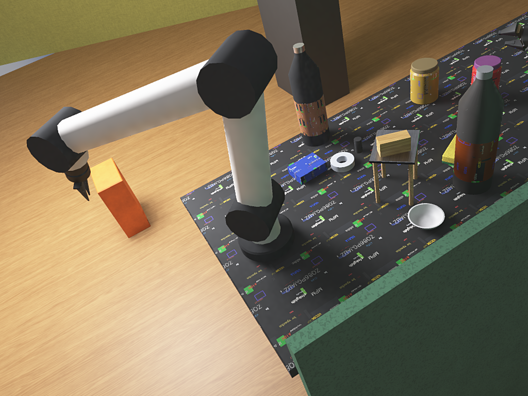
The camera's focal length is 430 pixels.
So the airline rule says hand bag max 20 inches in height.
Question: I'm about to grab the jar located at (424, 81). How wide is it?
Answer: Probably around 3.2 inches.

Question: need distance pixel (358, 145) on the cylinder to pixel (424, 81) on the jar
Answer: About 11.6 inches apart.

